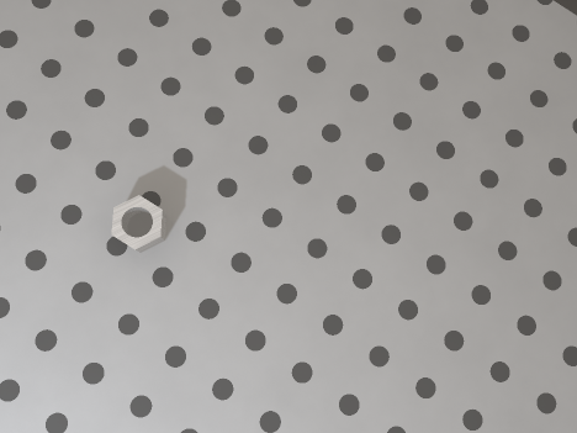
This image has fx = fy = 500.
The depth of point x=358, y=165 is 0.445 m.
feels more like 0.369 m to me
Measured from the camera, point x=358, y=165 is 0.445 m away.
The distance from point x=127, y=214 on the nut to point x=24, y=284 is 0.101 m.
